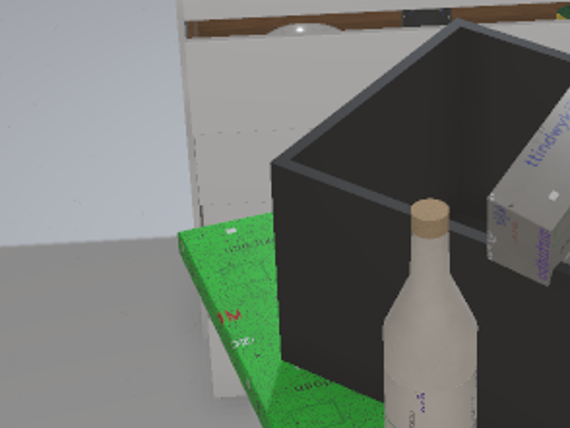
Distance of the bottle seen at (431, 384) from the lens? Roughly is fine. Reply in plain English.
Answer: The depth at the bottle seen at (431, 384) is 1.7 m.
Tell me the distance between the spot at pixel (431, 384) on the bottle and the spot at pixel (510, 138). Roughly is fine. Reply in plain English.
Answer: From the spot at pixel (431, 384) on the bottle to the spot at pixel (510, 138) it is 0.4 m.
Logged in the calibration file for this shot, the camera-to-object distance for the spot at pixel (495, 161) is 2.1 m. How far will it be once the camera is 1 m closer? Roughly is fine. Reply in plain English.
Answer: Going by the figure you gave, it's 1.1 m.
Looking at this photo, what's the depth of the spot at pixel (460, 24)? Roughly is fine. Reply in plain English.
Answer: The depth at the spot at pixel (460, 24) is 2 m.
